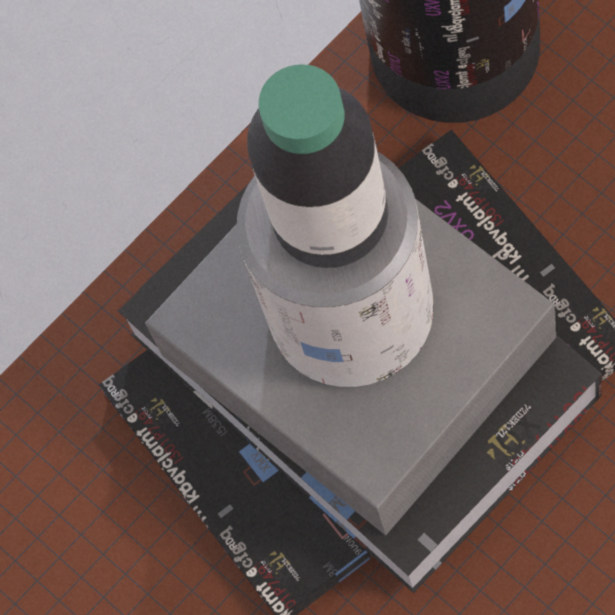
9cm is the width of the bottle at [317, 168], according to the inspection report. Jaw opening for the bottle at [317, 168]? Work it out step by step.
Actual size ≈ 9.0 cm, as given
There's nothing to calculate: the width is 9.0 cm.
